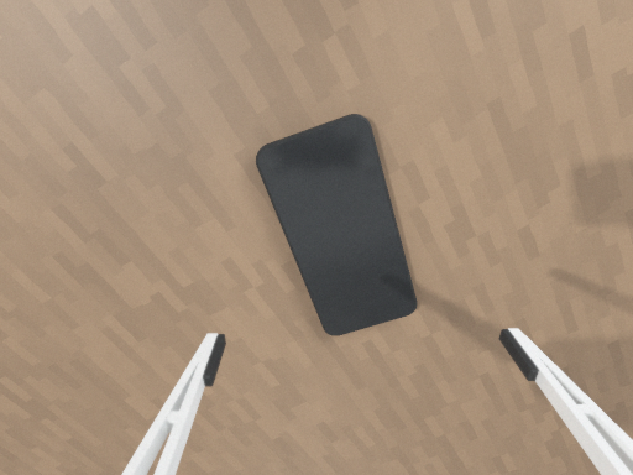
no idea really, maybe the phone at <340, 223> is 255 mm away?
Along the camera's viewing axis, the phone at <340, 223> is 220 mm out.
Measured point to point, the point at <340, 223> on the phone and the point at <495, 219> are 105 mm apart.
